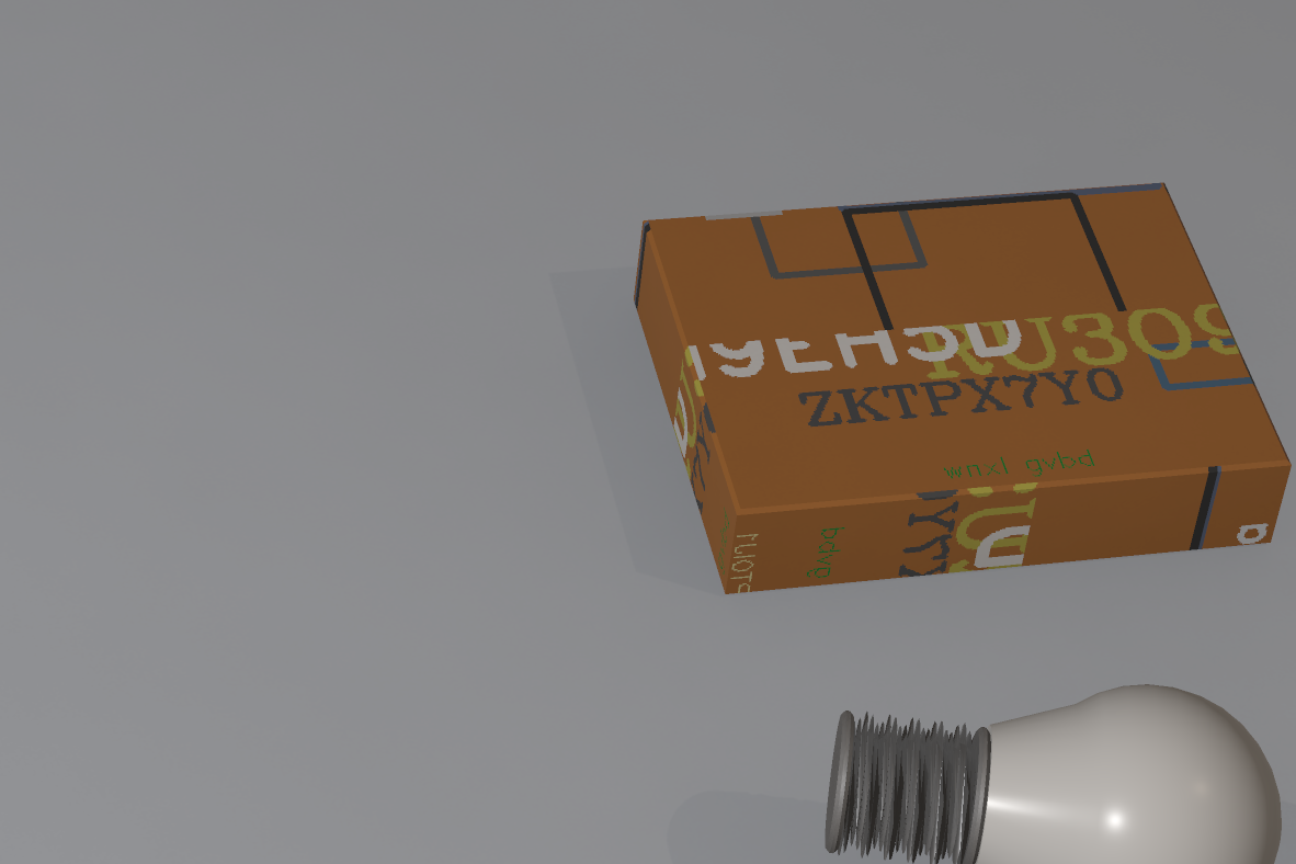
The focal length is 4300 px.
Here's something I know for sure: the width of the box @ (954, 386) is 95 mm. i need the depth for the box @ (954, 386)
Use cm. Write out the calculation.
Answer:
Physical size = 9.5 cm (given)
Edges: (668, 409), (1241, 354)
Size in pixels = √((1241 - 668)² + (409 - 354)²) = 576 px
Depth = focal length × physical size / size in pixels = 4300 × 9.5 / 576 = 70.9 cm
